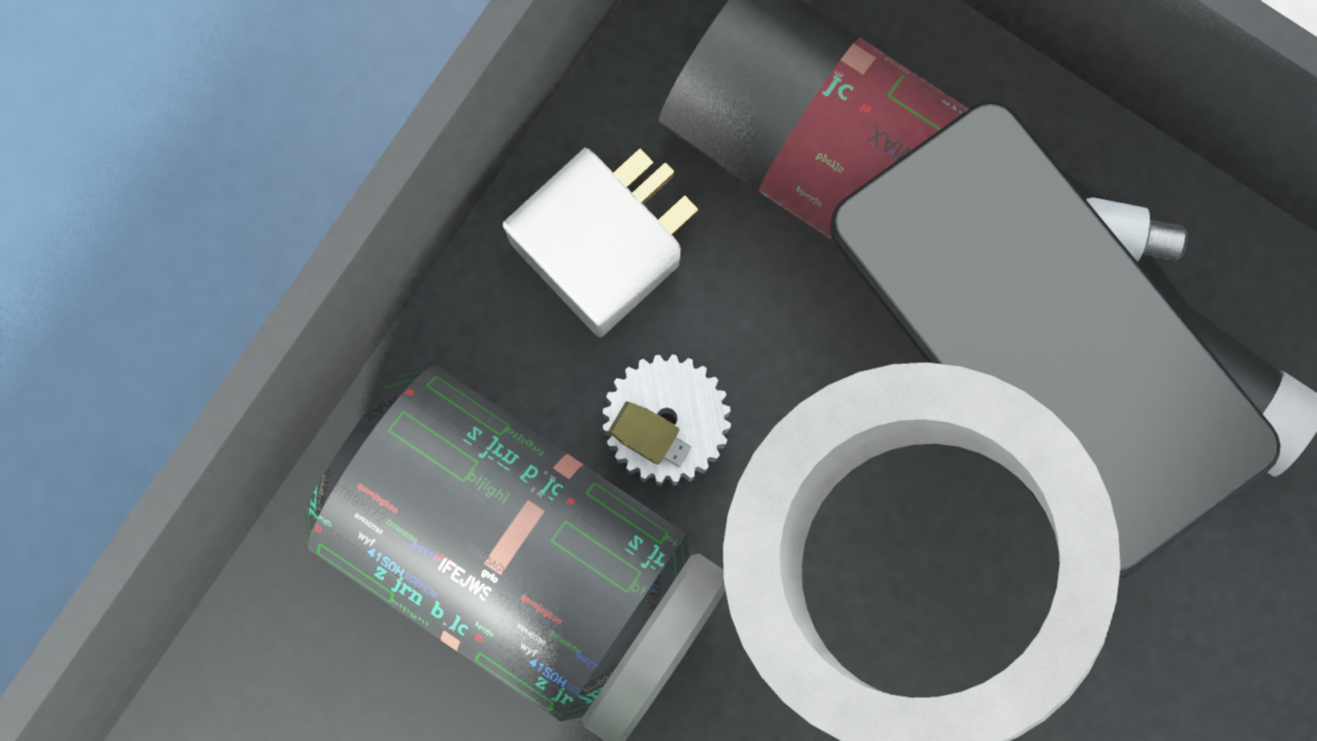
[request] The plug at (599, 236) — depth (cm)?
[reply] 67.6 cm
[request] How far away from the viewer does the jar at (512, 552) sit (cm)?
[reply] 63.8 cm
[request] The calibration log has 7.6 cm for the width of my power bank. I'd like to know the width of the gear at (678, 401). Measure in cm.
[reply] 3.9 cm
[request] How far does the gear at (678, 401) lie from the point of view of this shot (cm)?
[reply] 69.4 cm
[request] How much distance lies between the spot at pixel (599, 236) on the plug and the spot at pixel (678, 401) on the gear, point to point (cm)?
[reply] 6.1 cm
